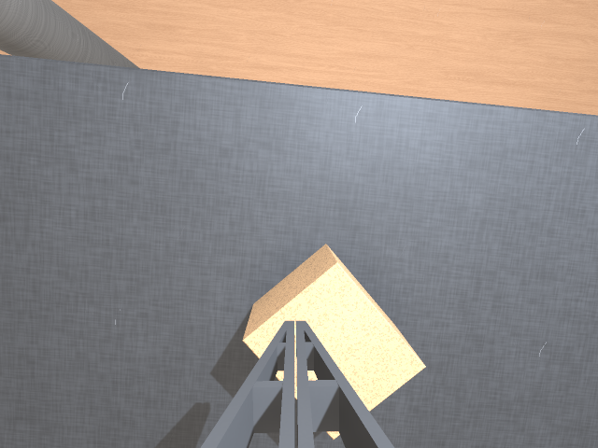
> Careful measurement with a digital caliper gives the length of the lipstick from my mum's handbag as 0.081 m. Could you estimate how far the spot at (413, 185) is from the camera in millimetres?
Looks like 289 millimetres.
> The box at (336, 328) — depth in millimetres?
The box at (336, 328) sits about 227 millimetres away.
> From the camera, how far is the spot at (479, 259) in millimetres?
It's about 298 millimetres away.
